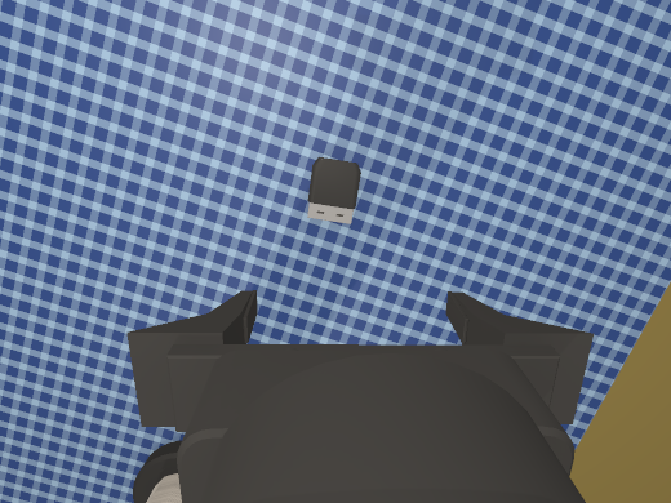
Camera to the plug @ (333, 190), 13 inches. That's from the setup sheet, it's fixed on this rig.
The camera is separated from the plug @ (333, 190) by 13 inches.
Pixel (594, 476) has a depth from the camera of 54.2 inches.
